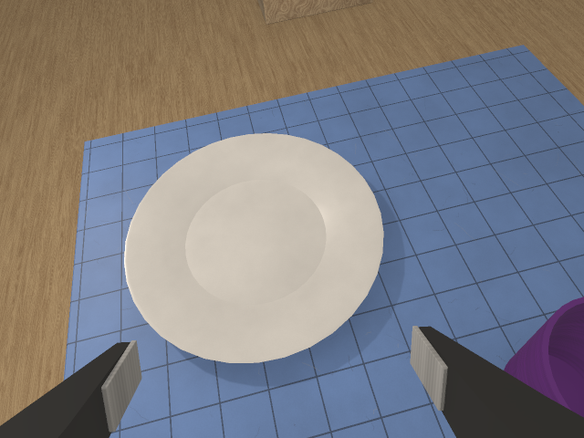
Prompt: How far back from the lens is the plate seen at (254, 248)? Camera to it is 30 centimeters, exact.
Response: 30 centimeters

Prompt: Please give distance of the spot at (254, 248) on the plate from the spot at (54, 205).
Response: around 112.5 centimeters

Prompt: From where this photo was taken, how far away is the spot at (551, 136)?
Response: around 34.4 centimeters

